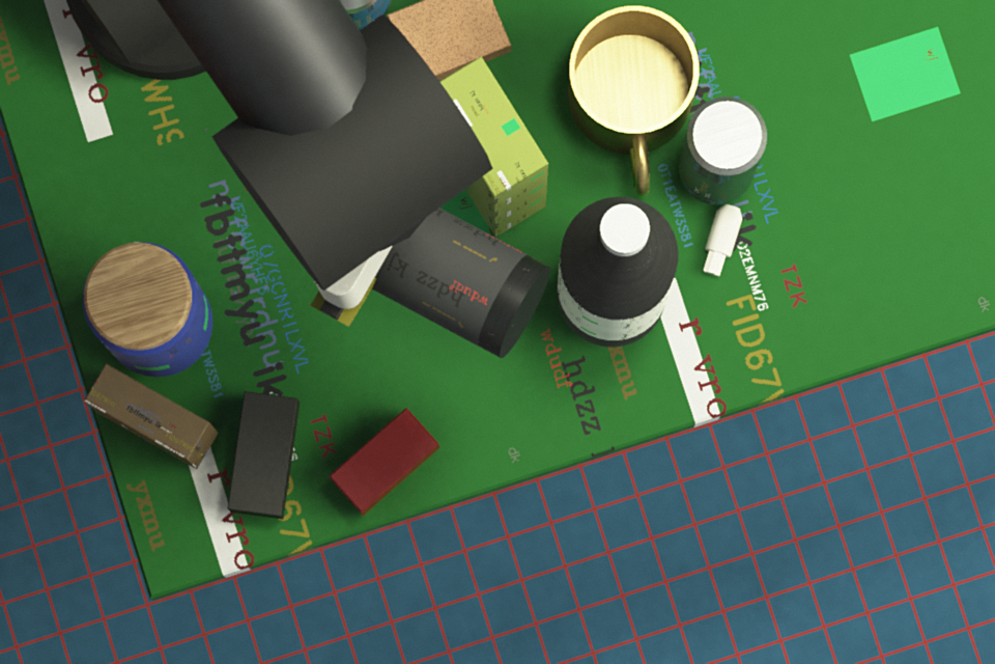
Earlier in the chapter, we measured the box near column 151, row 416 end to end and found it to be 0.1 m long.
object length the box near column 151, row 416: 0.1 m
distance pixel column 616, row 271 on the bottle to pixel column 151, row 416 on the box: 0.4 m
